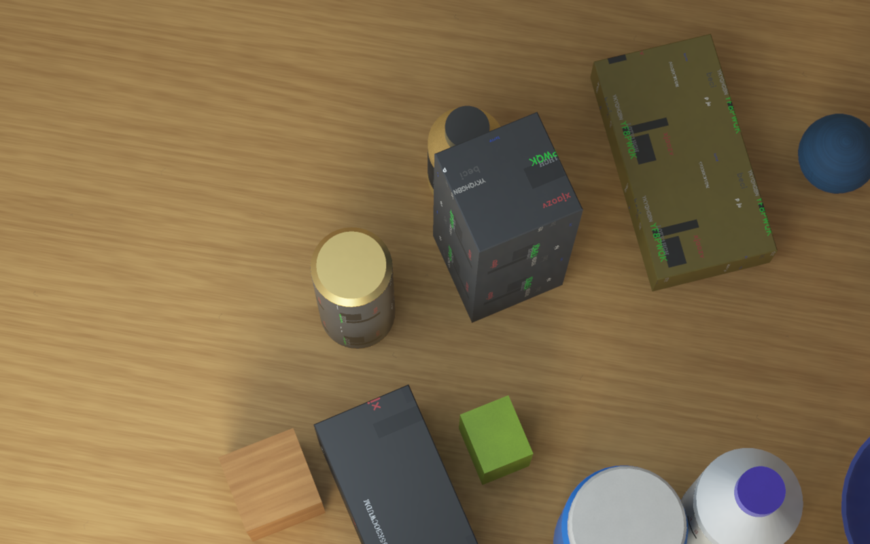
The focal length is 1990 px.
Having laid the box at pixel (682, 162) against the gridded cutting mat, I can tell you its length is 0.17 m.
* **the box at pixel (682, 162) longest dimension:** 0.17 m
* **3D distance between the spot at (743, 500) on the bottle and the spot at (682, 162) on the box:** 0.28 m
